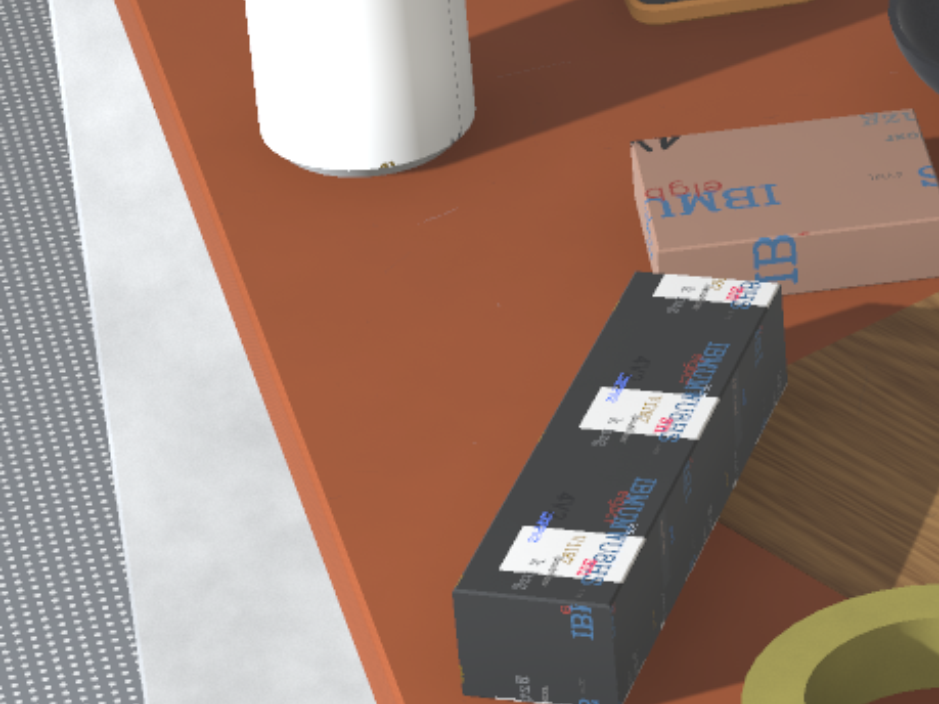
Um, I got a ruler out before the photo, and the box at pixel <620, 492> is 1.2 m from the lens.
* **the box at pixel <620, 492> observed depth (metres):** 1.2
